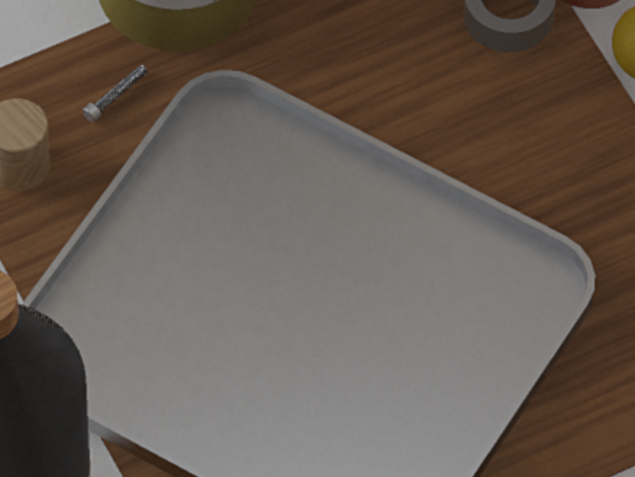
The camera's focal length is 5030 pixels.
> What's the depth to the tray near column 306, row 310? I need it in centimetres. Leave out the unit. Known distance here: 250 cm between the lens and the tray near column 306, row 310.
250
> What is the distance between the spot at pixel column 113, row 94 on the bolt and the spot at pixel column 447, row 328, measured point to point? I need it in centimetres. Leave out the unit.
21
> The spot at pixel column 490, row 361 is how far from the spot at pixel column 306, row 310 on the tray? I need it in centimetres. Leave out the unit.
10
